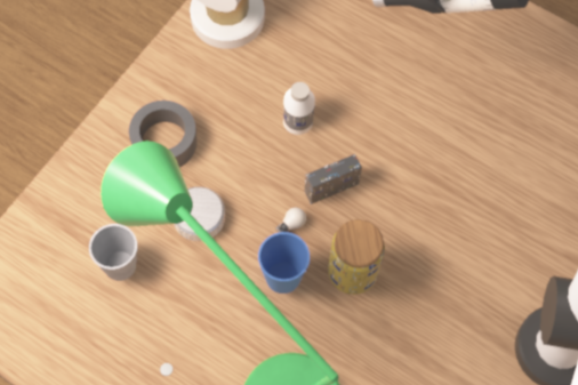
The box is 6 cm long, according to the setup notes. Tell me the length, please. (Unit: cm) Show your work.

Physical size = 6.0 cm (from the question)
No estimate is needed, so the answer is 6.0 cm.
